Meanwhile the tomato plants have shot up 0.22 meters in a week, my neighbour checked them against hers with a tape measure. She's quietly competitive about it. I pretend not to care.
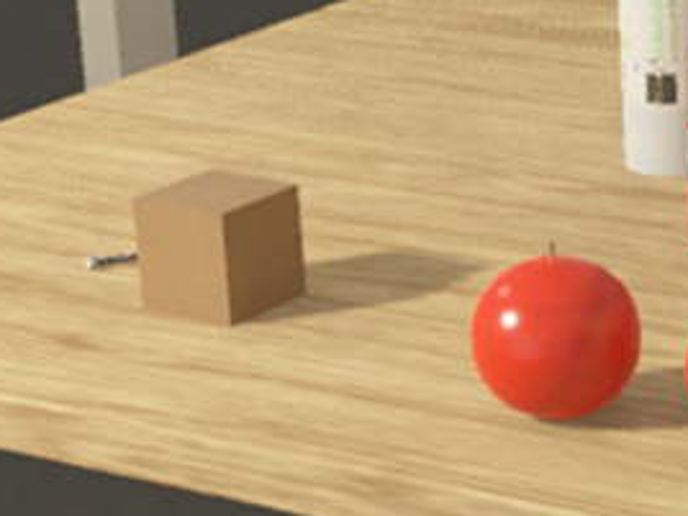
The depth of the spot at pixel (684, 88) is 1.84 meters.
